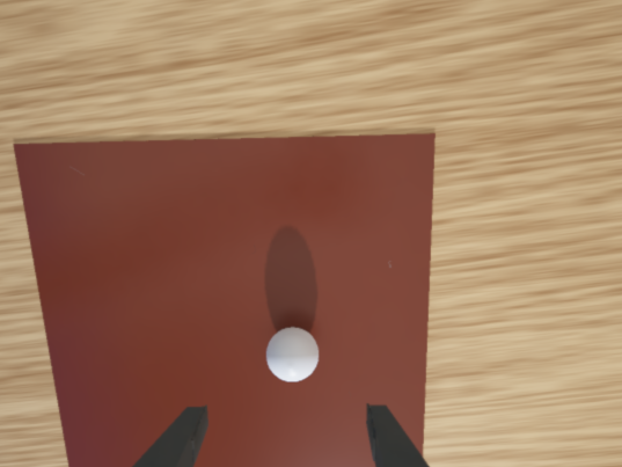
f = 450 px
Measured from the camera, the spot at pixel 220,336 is 36.7 cm away.
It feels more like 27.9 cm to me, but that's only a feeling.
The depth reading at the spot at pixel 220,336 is 36.7 cm.
